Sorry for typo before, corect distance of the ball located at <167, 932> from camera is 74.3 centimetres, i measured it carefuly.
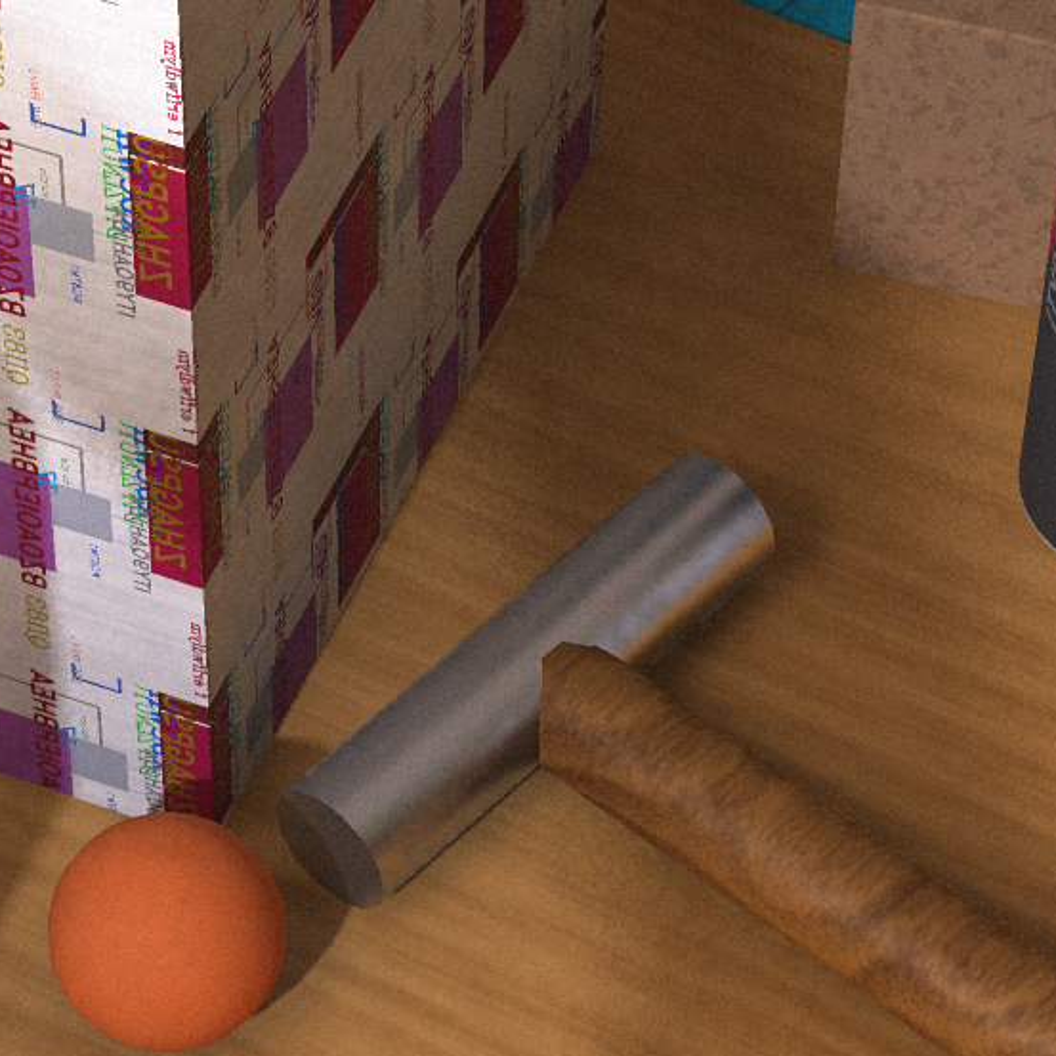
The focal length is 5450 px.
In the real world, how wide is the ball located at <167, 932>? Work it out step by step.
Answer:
Distance = 74.3 cm (given)
Endpoints: (48, 931), (285, 931)
Span in the image = 285 - 48 = 237 px
True span = distance · span in the image / focal length = 74.3 · 237 / 5450 = 3.2 cm
